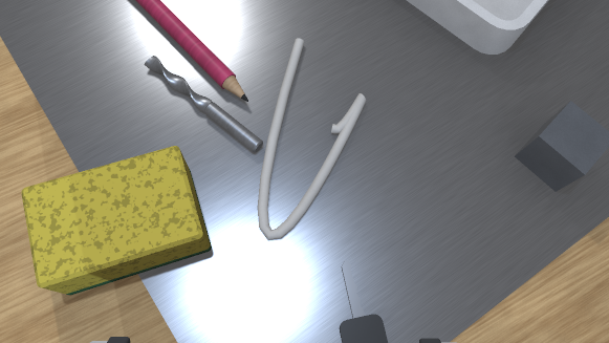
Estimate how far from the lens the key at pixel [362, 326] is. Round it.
Roughly 0.3 metres.

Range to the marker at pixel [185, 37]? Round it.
Roughly 0.35 metres.

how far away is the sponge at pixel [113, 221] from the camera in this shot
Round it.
Roughly 0.27 metres.

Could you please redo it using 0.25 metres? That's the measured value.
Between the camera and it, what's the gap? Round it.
0.25 metres.

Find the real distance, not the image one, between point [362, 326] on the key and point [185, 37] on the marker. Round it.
Roughly 0.2 metres.

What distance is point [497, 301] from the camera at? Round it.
Roughly 0.28 metres.

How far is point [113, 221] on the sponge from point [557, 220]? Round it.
Roughly 0.25 metres.

